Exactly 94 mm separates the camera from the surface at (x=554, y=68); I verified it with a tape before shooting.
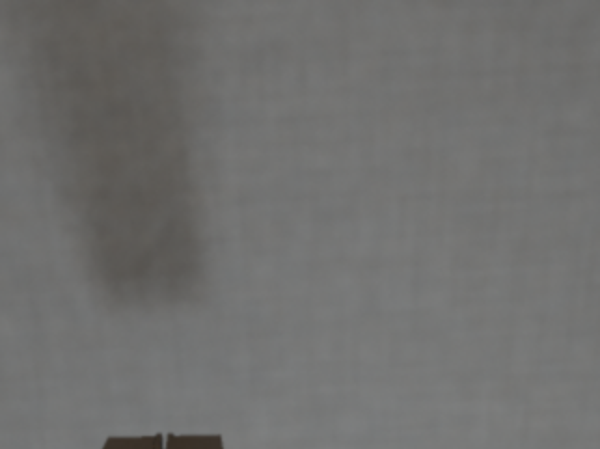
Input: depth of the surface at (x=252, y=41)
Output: About 89 mm.
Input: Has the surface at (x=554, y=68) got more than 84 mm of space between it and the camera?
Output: Yes.
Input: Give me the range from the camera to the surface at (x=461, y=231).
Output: About 100 mm.
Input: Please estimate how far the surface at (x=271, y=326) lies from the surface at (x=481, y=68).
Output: About 43 mm.
